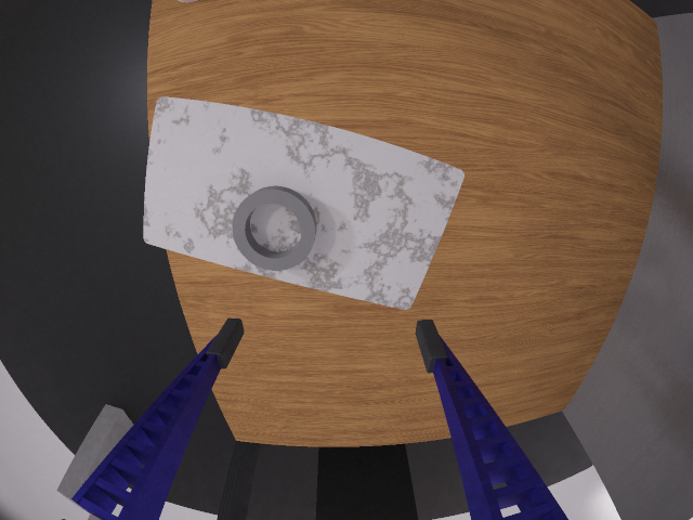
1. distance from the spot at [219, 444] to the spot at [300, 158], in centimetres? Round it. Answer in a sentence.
I'd say 237 cm.
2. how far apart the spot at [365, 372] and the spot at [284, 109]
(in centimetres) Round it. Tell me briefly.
45 cm or so.
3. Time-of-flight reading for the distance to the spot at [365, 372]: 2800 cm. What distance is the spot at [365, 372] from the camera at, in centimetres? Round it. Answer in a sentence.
2800 cm can't be right. It looks like about 51 cm.
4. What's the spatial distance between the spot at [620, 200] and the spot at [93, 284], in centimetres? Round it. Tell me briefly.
~218 cm
